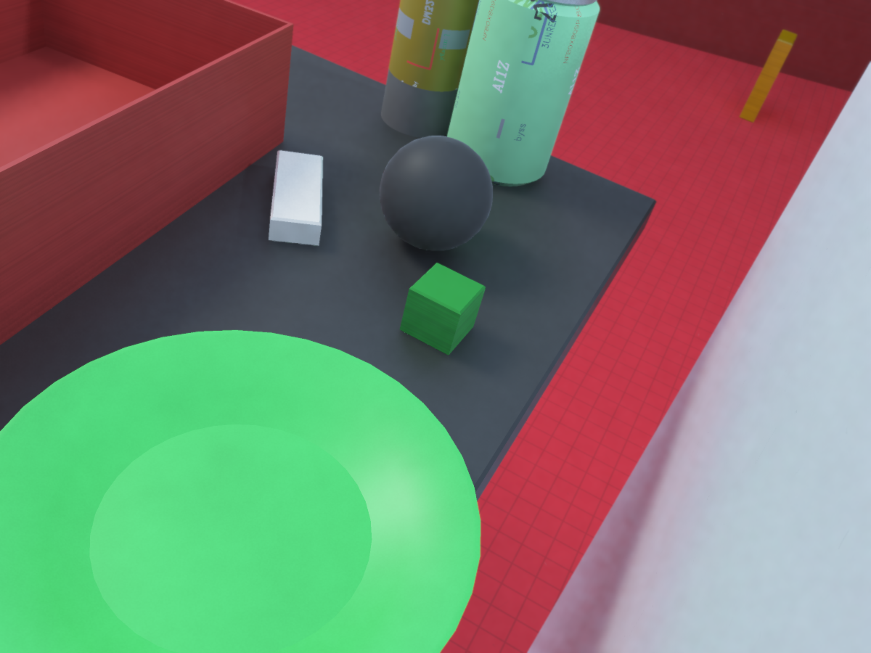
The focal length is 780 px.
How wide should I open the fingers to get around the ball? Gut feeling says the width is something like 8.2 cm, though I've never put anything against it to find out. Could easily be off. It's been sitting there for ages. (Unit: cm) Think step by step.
Distance ≈ 47.4 cm
Edges: (379, 193), (492, 193)
Apparent span = 492 - 379 = 113 px
Physical span = distance · apparent span / focal length = 47.4 · 113 / 780 = 6.9 cm
